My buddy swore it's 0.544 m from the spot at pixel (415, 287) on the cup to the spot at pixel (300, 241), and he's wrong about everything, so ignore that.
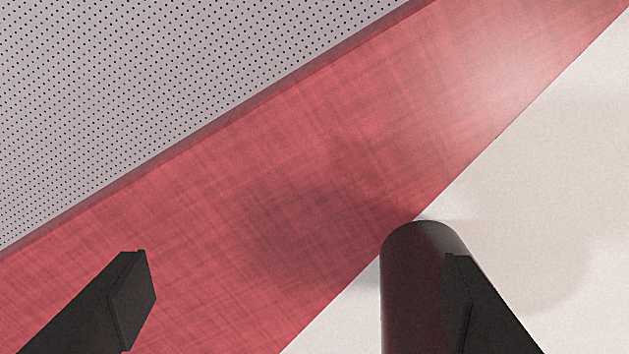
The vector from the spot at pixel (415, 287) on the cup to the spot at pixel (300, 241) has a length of 0.077 m.
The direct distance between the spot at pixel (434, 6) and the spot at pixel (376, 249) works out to 0.127 m.
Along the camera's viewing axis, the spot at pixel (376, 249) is 0.237 m out.
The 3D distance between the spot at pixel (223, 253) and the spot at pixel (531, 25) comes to 0.19 m.
